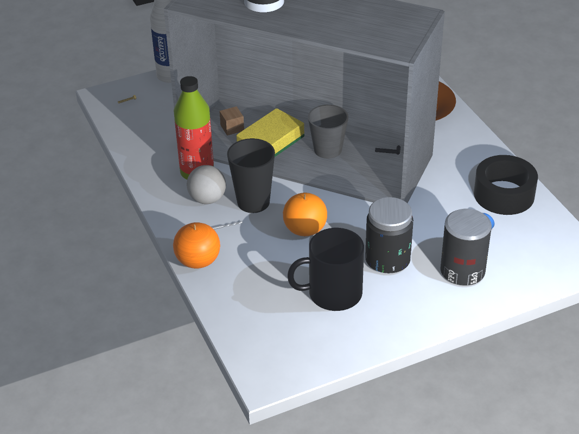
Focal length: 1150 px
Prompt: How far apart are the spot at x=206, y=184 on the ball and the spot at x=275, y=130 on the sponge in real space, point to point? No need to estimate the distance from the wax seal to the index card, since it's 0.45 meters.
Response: Approx. 0.21 meters.

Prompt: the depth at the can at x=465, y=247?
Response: Approx. 1.82 meters.

